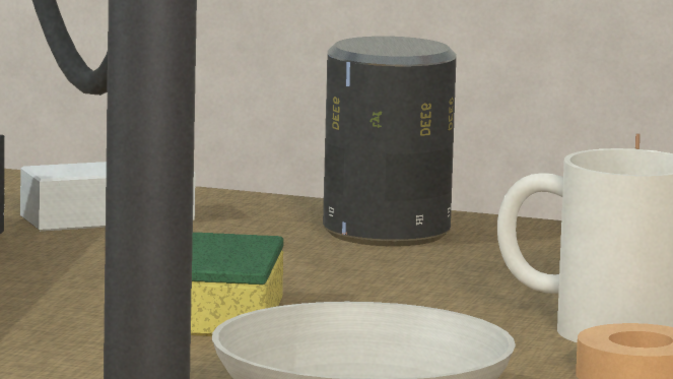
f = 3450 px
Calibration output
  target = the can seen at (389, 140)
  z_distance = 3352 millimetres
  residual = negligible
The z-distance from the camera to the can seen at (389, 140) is 3352 millimetres.
